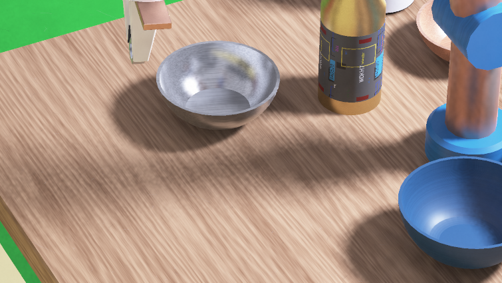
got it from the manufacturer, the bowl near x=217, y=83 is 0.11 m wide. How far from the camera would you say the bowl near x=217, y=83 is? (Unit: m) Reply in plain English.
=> It's 2.27 m away.
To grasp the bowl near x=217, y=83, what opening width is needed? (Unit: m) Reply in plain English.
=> 0.11 m wide.
